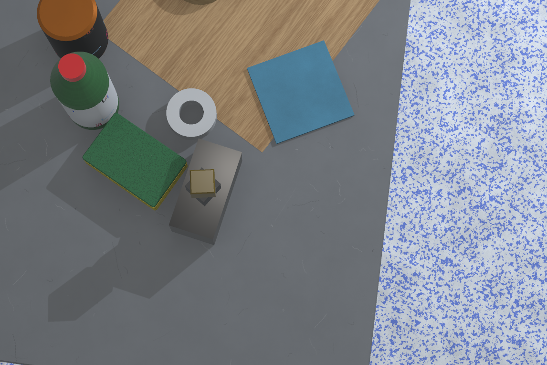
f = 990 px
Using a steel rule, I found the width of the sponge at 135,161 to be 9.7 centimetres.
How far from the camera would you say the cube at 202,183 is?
150.6 centimetres

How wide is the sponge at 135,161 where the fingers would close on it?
9.7 centimetres

